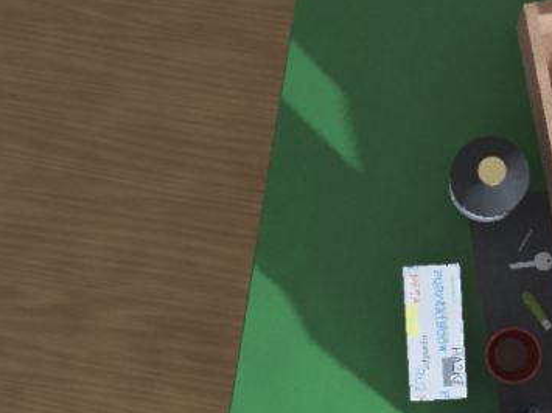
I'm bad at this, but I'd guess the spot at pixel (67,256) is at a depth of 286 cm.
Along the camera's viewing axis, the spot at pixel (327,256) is 292 cm out.
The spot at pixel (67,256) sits 362 cm from the camera.
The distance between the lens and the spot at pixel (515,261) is 290 cm.
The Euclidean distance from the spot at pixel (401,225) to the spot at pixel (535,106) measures 23 cm.
